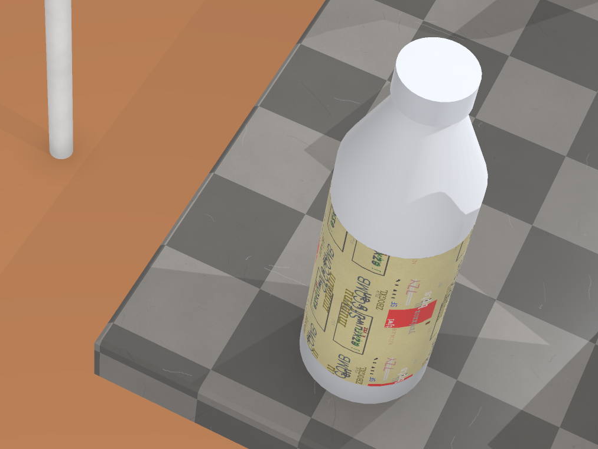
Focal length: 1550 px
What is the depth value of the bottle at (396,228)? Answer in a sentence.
That's 56.3 centimeters.
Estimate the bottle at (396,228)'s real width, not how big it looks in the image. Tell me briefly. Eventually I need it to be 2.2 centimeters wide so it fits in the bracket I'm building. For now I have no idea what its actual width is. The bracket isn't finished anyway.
Approximately 5.6 centimeters.
